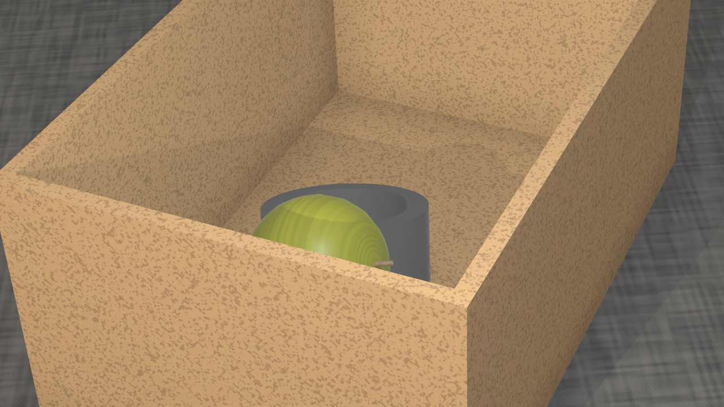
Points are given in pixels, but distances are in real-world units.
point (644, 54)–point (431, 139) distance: 22.3 cm.
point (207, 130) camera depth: 99.3 cm.
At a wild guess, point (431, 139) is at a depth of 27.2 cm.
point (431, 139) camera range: 111.3 cm.
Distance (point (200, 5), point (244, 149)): 13 cm.
